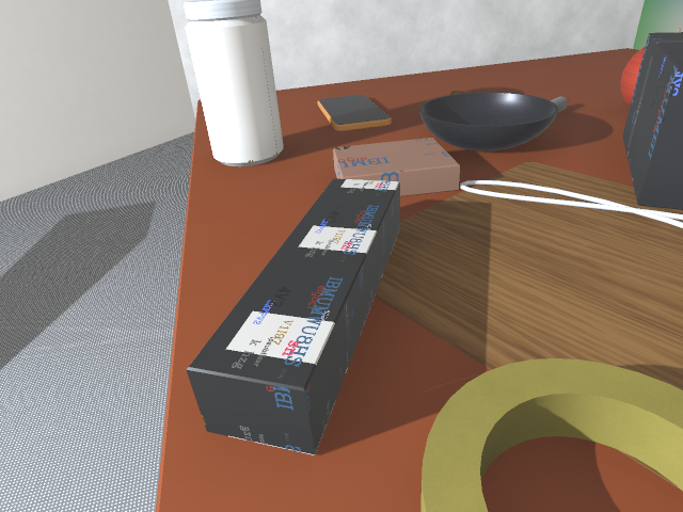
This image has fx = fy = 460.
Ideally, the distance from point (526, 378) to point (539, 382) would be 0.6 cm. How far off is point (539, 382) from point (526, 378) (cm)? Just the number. 0.5
